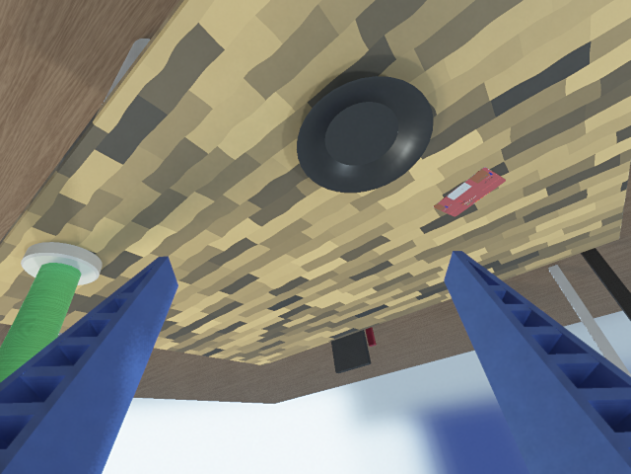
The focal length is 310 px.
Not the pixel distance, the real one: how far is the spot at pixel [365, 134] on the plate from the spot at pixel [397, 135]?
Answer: 37 mm
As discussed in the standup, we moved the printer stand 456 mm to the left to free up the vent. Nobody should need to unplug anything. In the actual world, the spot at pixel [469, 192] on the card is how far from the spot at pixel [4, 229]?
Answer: 1733 mm
